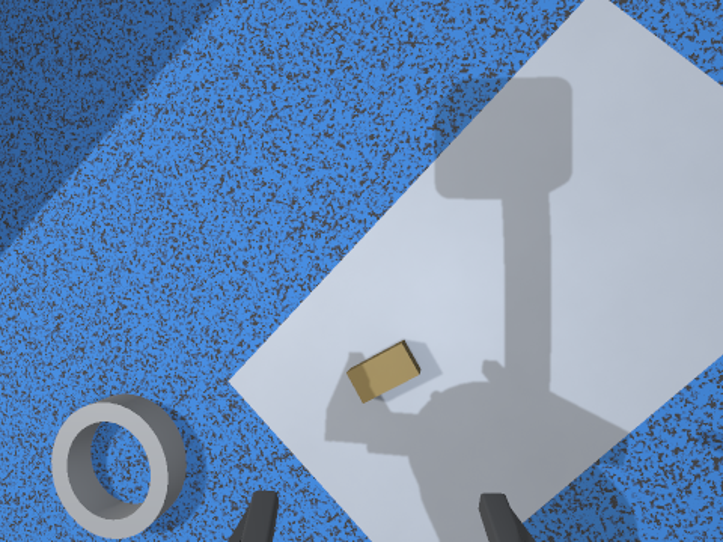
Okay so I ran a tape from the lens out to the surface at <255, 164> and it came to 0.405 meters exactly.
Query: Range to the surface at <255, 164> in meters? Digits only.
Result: 0.405
